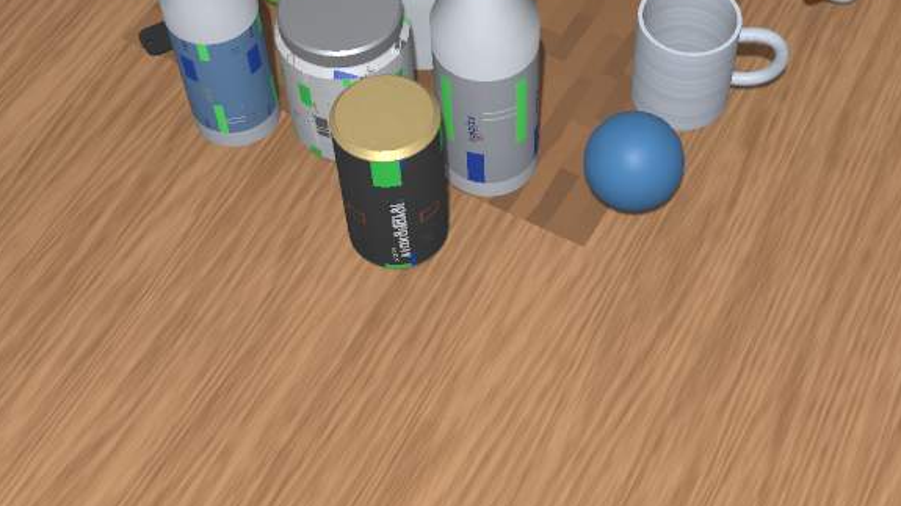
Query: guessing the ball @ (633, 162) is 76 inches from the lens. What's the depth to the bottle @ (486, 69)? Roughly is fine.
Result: 34 inches.
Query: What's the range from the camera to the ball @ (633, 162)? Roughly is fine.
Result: 36 inches.
